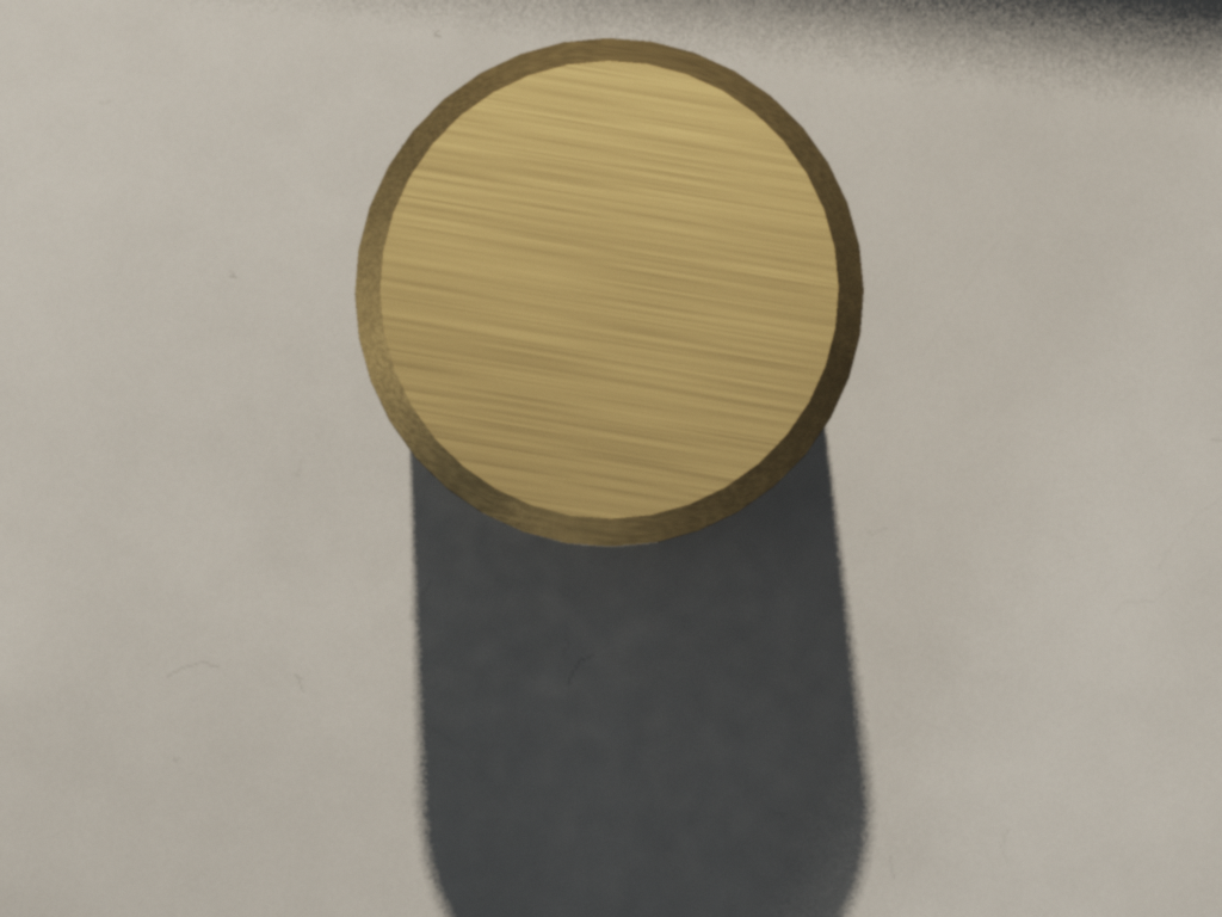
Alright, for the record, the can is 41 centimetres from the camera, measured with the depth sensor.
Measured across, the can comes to 7.3 centimetres.
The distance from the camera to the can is 41 centimetres.
